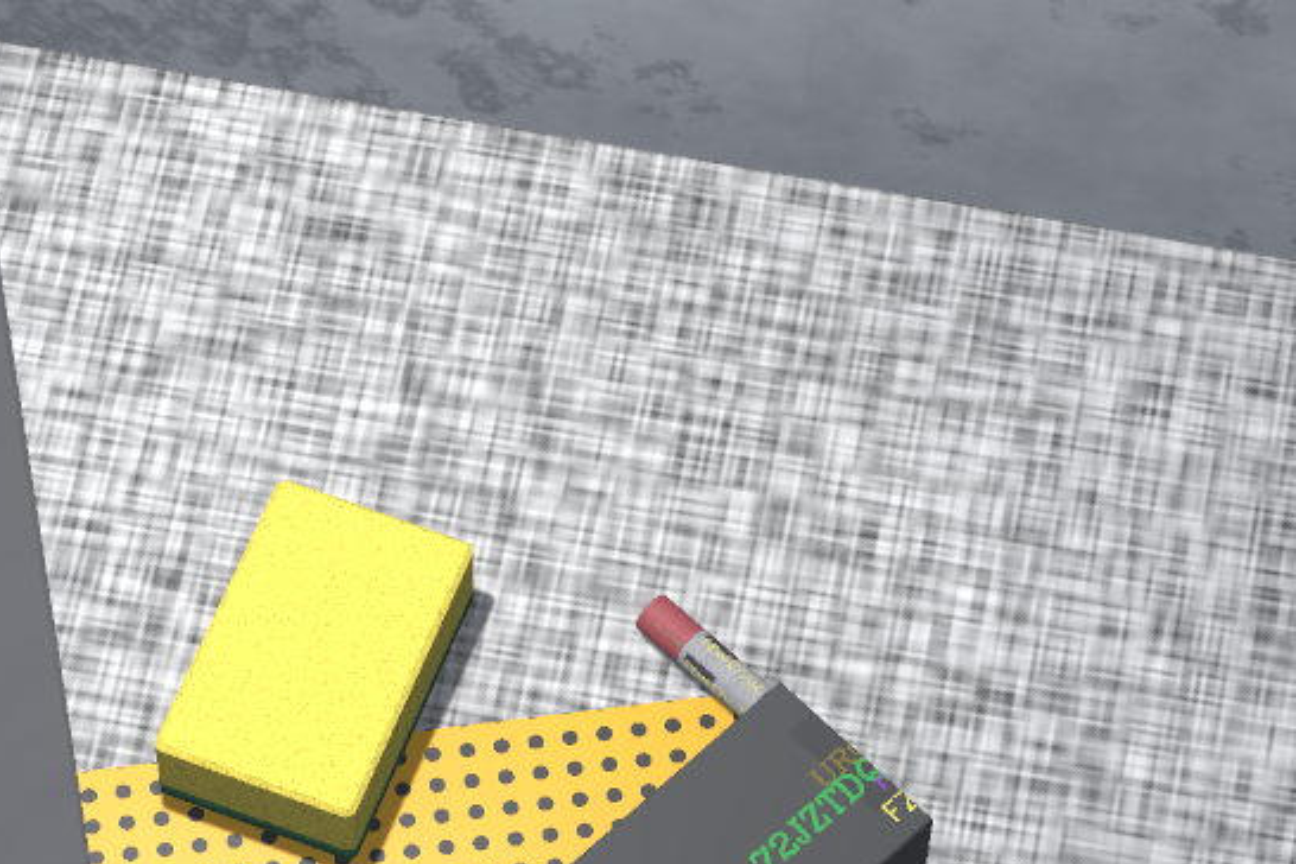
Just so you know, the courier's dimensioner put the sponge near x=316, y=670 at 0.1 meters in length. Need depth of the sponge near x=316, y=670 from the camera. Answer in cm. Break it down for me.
Real size ≈ 10.0 cm (given)
Opposite edges: (245, 822), (384, 515)
Apparent size = √((384 − 245)² + (822 − 515)²) = 337 px
Focal length ≈ 5560 px
Depth = focal length × real size ÷ apparent size = 5560 × 10.0 ÷ 337 = 165.0 cm
